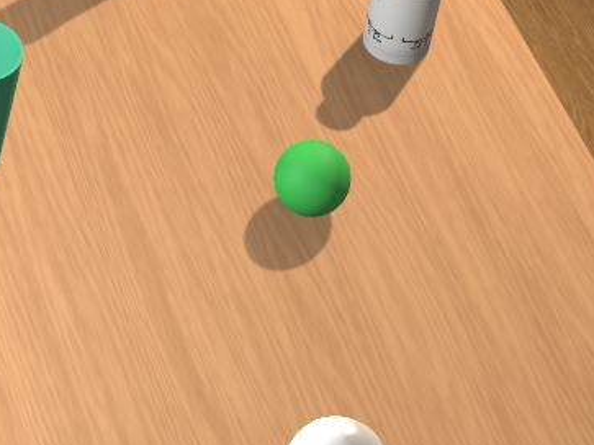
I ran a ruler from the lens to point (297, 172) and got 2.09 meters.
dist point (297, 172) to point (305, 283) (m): 0.09
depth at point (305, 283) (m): 2.08
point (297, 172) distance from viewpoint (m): 2.09
